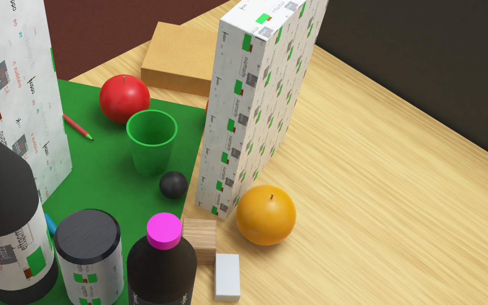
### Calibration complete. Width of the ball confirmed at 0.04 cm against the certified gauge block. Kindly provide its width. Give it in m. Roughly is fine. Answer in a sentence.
Roughly 0.04 meters. The 0.04 cm figure must have the wrong number or unit.

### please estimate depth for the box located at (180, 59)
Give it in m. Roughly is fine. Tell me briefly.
Around 0.83 meters.

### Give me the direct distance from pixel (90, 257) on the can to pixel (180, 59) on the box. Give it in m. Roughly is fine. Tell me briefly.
approx 0.44 meters

